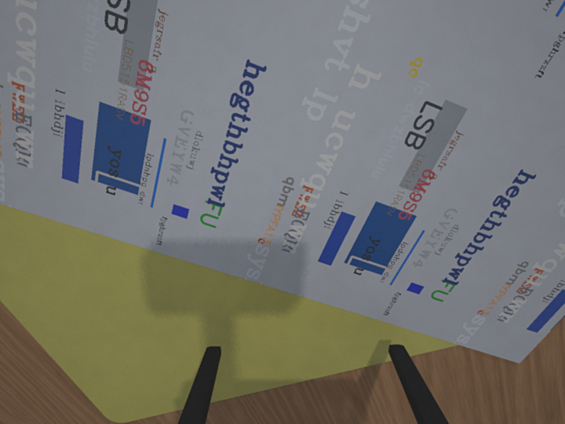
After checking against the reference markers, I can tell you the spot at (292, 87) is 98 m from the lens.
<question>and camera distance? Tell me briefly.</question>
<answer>Roughly 98 mm. The 98 m figure must have the wrong number or unit.</answer>
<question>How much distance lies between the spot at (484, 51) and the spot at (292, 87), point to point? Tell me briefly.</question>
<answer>Looks like 64 mm.</answer>
